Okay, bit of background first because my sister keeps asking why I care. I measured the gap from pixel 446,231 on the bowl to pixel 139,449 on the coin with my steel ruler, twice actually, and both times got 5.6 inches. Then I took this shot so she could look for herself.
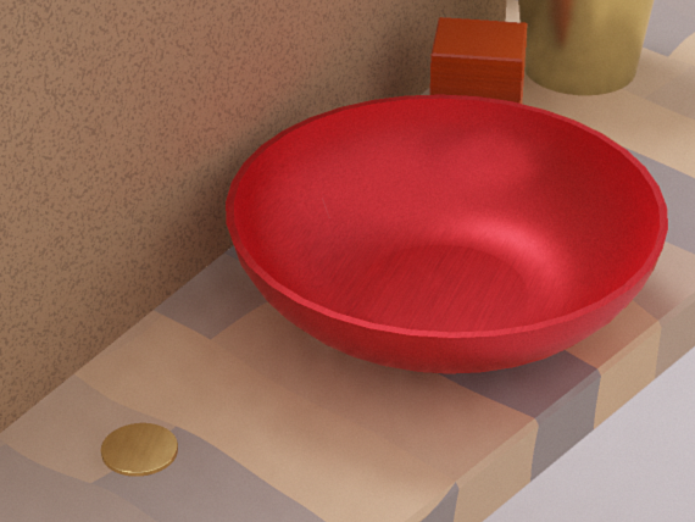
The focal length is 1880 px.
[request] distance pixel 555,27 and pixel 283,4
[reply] 5.1 inches
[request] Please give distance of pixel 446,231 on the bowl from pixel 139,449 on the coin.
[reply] 5.6 inches
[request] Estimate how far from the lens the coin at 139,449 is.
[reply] 21.1 inches
